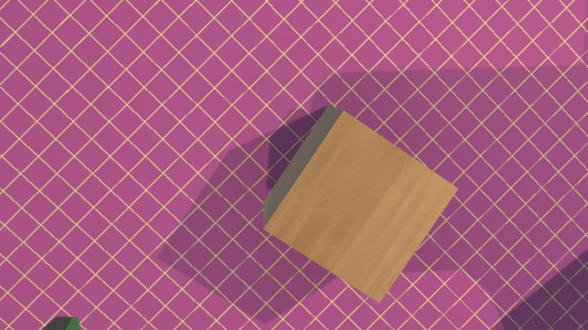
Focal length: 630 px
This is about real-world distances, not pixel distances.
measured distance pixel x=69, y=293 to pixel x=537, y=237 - 0.19 metres.
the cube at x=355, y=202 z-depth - 0.21 metres.
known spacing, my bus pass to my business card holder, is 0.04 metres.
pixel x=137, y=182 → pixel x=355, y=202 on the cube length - 0.09 metres.
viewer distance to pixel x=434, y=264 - 0.26 metres.
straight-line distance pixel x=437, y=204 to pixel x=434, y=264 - 0.06 metres.
